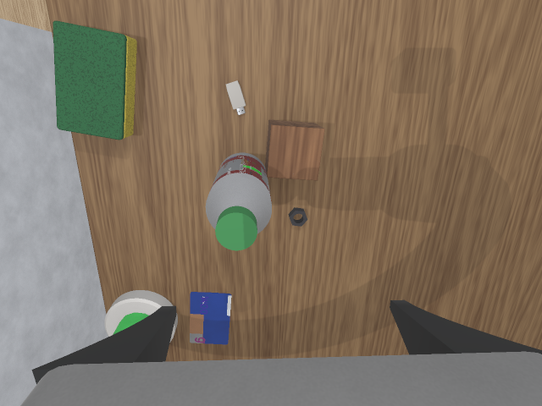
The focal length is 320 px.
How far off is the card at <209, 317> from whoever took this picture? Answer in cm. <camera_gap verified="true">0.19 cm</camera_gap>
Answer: 0.19 cm can't be right. It looks like about 42.6 cm.
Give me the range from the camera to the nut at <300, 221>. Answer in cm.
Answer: About 37.8 cm.
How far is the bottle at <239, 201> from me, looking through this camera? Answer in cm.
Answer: About 23.8 cm from the camera.
